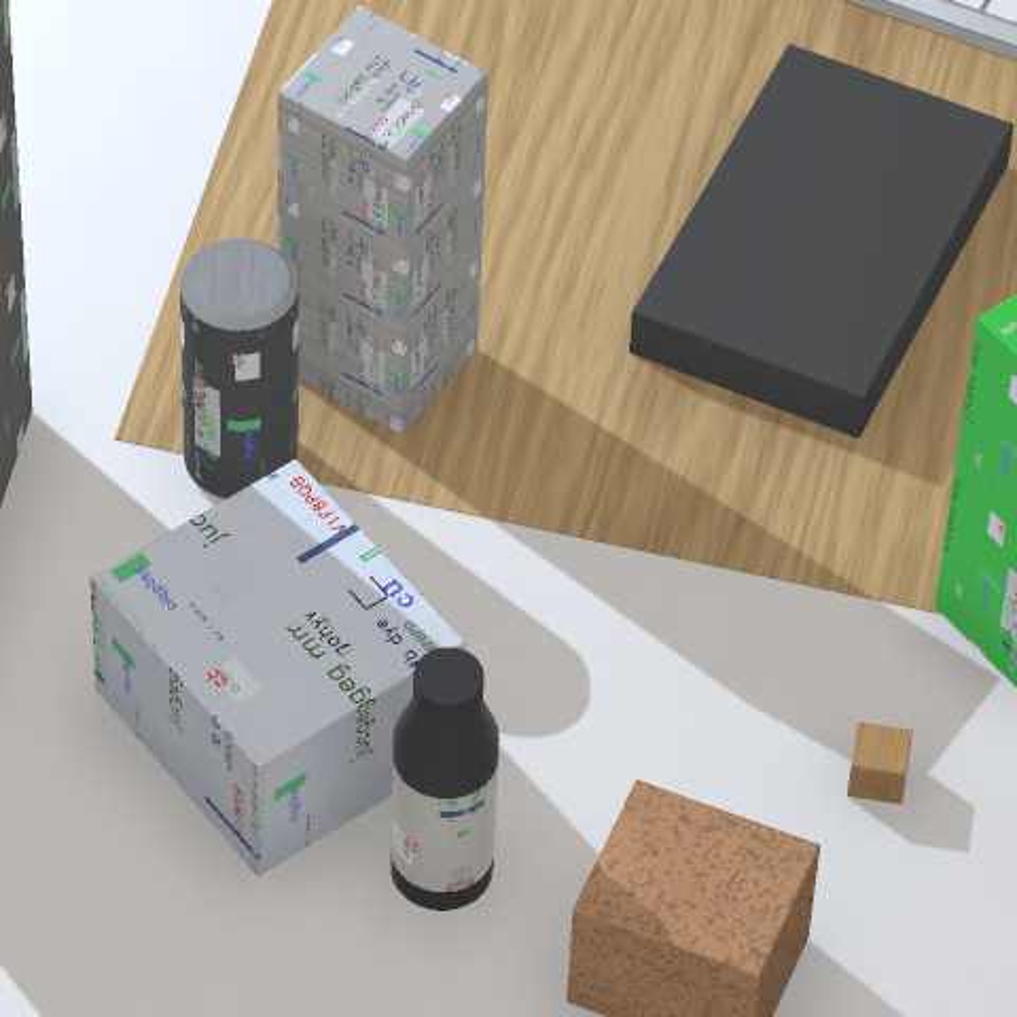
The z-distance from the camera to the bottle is 2.48 m.
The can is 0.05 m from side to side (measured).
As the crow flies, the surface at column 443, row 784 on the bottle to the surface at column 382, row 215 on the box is 0.27 m.
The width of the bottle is 0.04 m.
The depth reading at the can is 2.52 m.
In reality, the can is 0.05 m wide.
